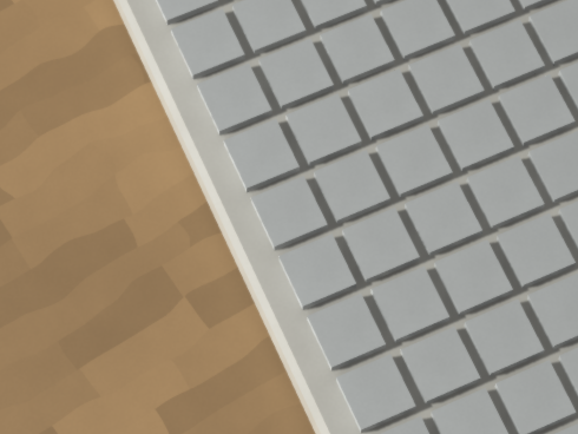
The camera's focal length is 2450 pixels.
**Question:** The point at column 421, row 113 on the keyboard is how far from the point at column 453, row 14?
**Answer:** My estimate is 3.4 cm.

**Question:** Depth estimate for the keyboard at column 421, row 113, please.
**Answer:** Somewhere near 68.6 cm.

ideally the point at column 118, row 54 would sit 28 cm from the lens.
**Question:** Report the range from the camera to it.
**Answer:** It's about 71.3 cm away.

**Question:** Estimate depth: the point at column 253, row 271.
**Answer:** Depth: 67.2 cm.

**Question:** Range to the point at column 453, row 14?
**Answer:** Close to 70.1 cm.

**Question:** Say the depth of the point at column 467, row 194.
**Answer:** Depth: 68 cm.

